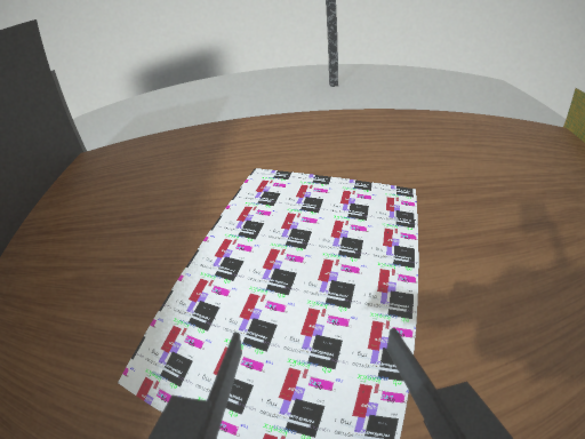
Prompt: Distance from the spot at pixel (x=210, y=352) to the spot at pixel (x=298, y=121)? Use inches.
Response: 15.7 inches

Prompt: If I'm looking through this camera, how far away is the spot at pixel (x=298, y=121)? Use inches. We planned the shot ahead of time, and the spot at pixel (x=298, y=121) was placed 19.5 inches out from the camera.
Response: 19.5 inches

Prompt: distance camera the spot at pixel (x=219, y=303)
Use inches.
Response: 9 inches

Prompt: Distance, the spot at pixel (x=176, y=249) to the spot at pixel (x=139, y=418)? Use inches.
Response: 7.1 inches

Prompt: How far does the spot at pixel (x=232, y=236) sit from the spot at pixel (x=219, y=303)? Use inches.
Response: 3.3 inches

